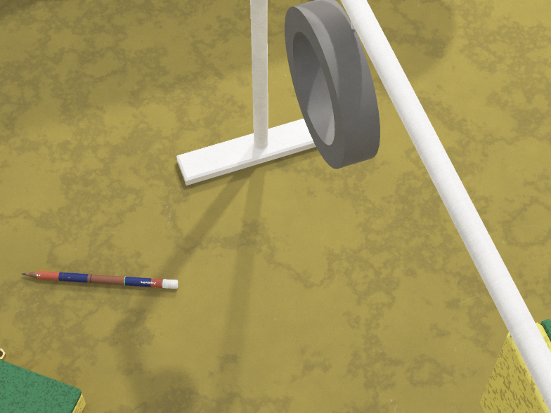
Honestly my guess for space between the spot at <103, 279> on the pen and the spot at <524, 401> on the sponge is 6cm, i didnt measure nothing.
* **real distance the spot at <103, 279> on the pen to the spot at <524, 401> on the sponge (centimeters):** 53
